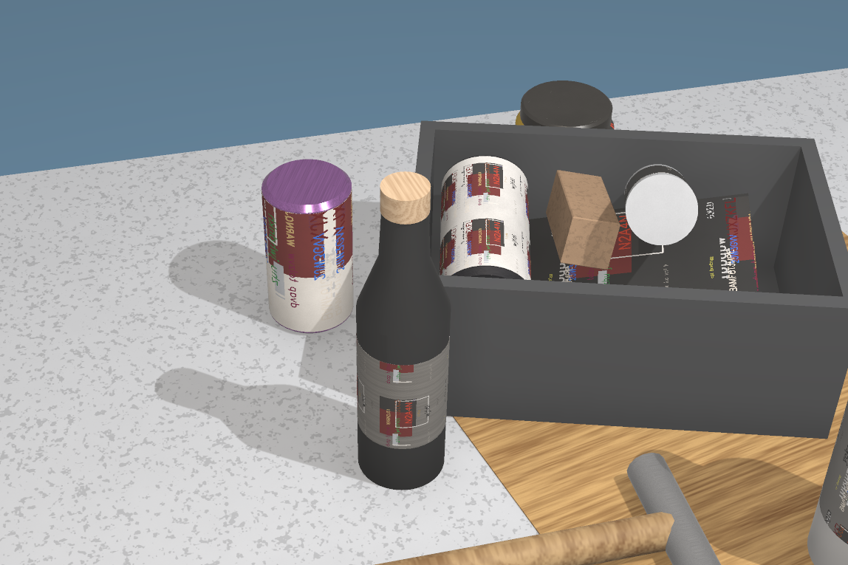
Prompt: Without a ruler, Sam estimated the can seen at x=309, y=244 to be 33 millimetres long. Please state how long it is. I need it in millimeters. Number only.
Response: 132

